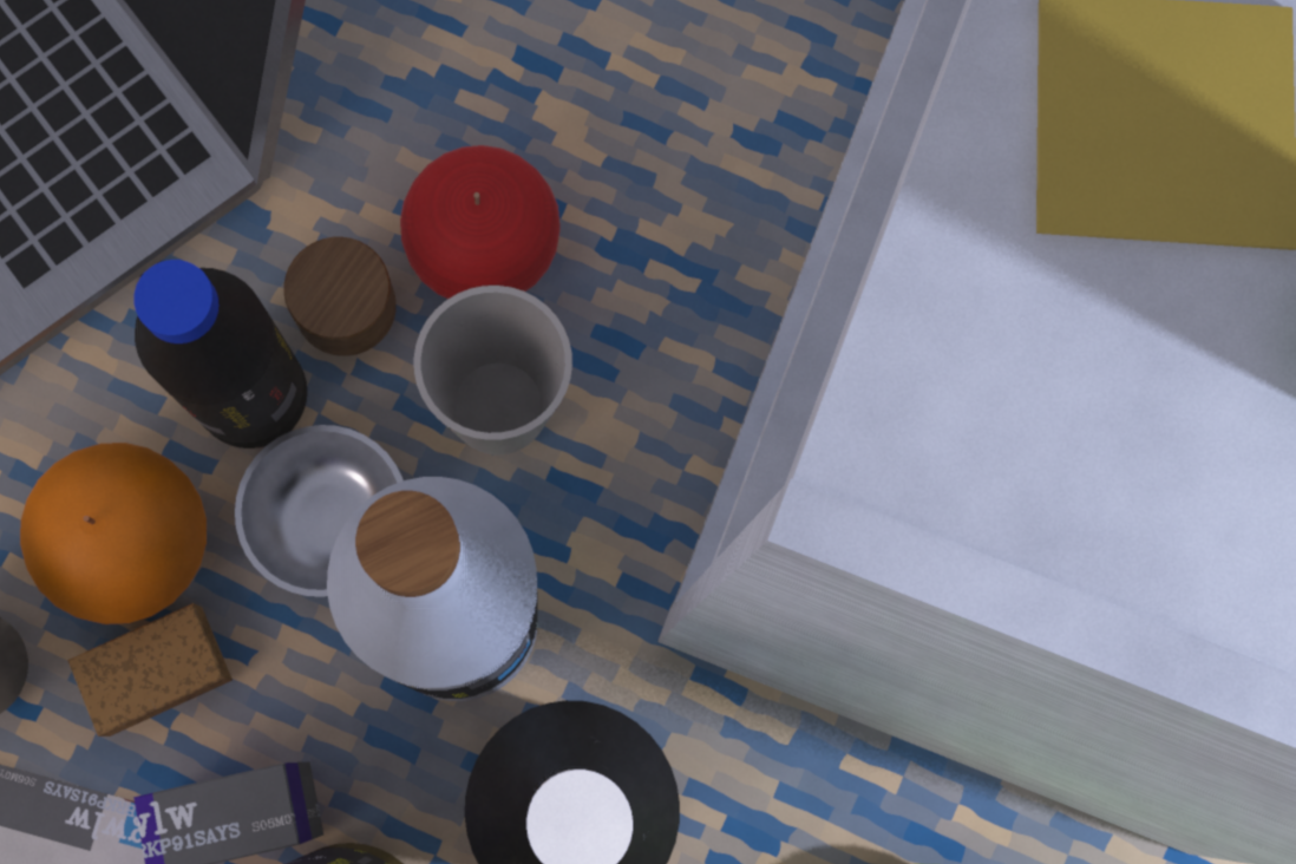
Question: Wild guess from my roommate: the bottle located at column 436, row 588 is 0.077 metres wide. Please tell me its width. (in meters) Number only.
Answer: 0.074

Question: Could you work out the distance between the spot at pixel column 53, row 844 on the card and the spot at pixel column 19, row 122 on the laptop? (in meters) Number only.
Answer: 0.348

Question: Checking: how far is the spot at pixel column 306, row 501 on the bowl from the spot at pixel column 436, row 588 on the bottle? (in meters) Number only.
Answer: 0.303

